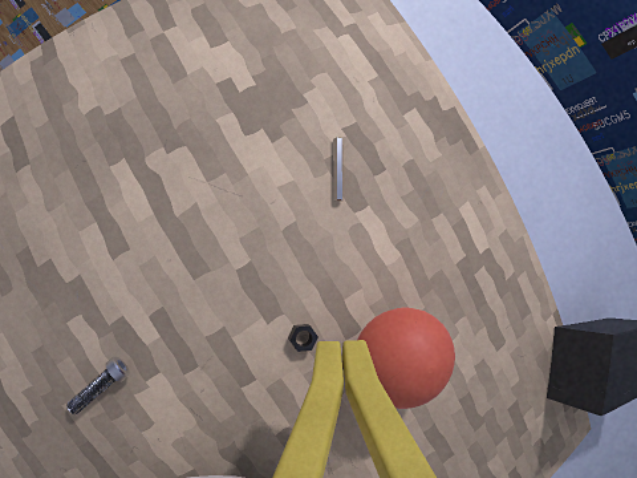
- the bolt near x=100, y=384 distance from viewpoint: 15.3 centimeters
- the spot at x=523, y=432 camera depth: 22.9 centimeters
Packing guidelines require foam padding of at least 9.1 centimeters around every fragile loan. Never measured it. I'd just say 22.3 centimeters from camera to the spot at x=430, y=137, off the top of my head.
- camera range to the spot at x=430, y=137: 22.1 centimeters
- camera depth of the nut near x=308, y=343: 18.8 centimeters
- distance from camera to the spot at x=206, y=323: 17.9 centimeters
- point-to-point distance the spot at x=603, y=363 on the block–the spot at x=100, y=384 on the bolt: 30 centimeters
